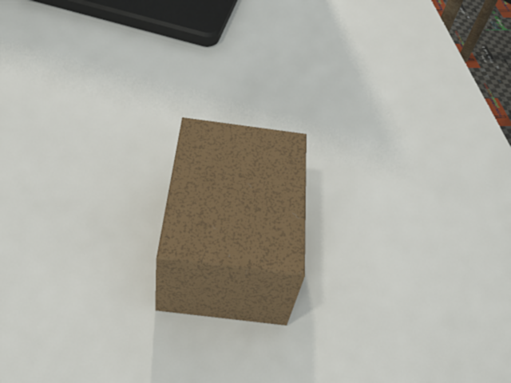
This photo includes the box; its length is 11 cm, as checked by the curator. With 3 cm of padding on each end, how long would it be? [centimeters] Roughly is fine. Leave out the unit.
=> 17
